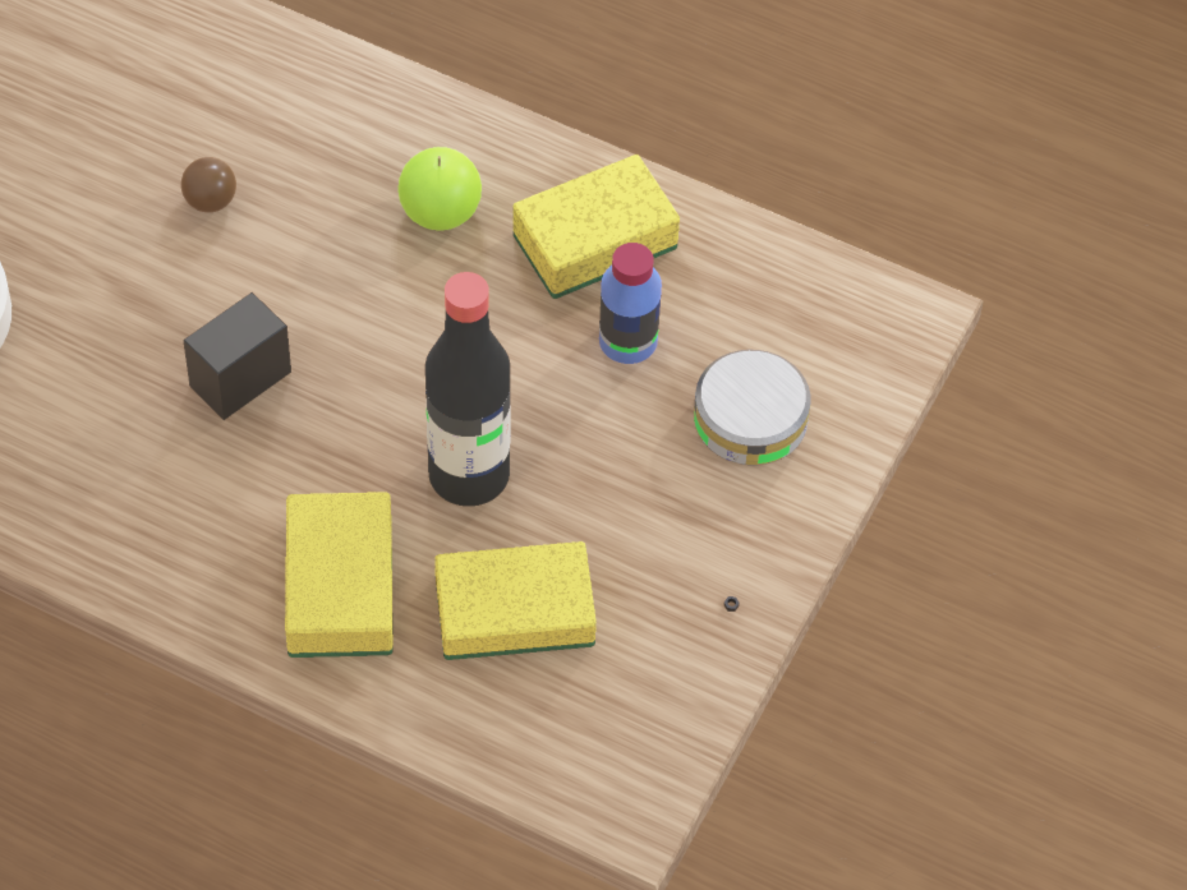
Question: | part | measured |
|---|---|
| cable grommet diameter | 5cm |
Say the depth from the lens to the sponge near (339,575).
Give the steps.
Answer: True size ≈ 7.4 cm
Edge pixels: (286, 575), (391, 574)
Size in the image = √((391 − 286)² + (575 − 574)²) = 105 px
Focal length ≈ 3290 px
Depth = focal length × true size ÷ size in the image = 3290 × 7.4 ÷ 105 = 231.9 cm
